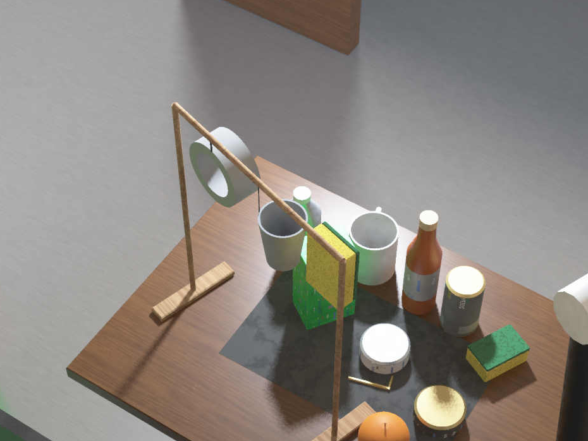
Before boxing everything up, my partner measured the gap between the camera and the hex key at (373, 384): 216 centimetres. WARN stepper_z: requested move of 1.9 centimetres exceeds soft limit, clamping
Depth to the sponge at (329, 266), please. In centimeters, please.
178 centimetres
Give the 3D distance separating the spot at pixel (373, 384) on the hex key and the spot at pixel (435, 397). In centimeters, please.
11 centimetres
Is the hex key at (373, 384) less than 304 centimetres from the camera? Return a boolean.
True
